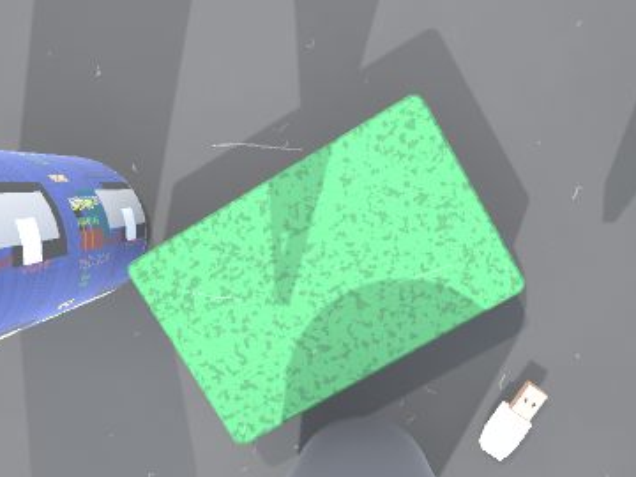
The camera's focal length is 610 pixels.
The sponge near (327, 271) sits 0.199 m from the camera.
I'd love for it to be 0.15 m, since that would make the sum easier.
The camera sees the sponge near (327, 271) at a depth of 0.199 m.
